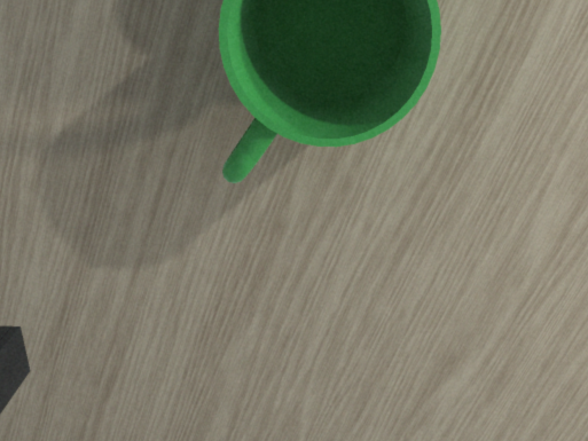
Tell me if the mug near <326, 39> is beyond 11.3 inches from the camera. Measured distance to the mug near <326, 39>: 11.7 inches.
Yep

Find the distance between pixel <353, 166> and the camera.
12.9 inches

